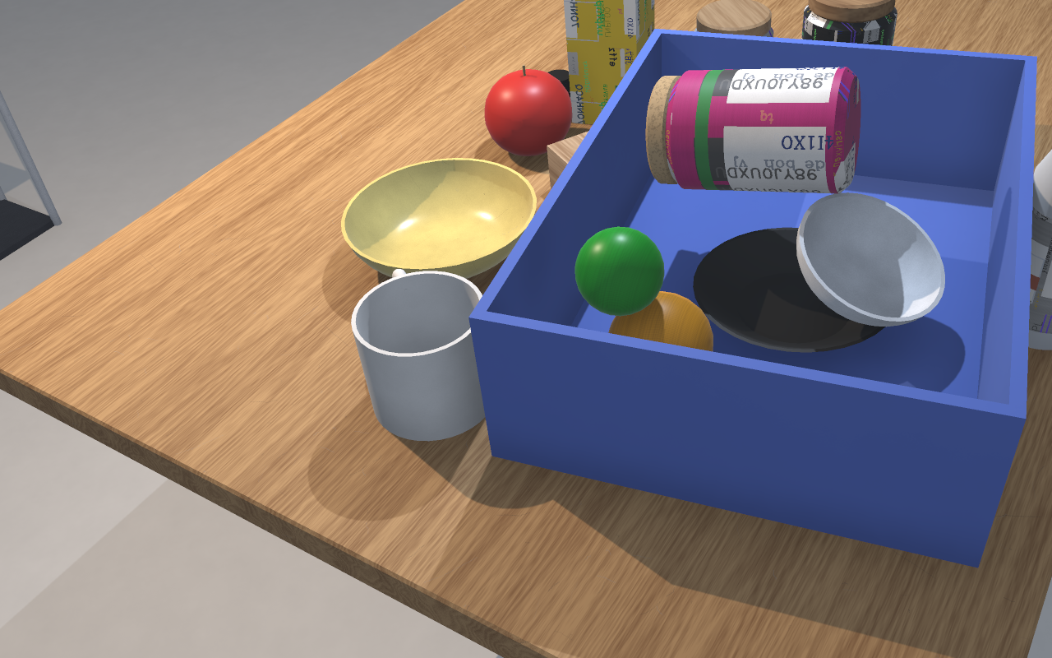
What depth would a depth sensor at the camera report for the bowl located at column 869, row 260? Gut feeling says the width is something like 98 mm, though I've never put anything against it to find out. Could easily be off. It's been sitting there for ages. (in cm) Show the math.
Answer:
Physical size: about 10.6 cm
Opposite edges: (799, 226), (941, 297)
Size in pixels = sqrt((941 - 799)^2 + (297 - 226)^2) = 159 px
Focal length: about 1010 px
Depth = focal length * physical size / size in pixels = 1010 * 10.6 / 159 = 67.3 cm
